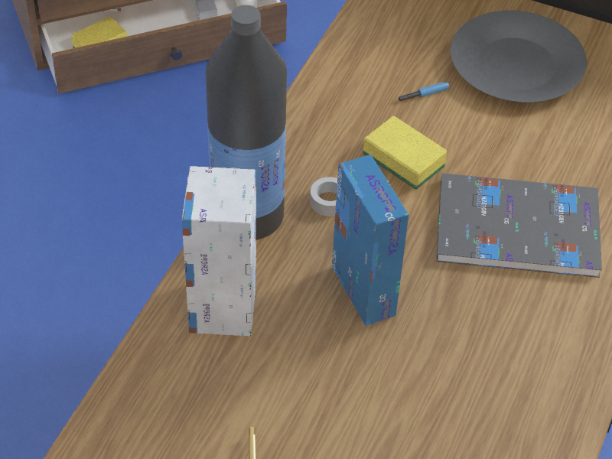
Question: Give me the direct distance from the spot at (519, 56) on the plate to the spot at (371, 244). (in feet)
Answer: about 1.7 ft

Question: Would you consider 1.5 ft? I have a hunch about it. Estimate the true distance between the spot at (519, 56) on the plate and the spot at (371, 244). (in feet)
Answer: about 1.7 ft

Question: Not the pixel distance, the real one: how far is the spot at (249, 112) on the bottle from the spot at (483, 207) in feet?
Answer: about 1.1 ft

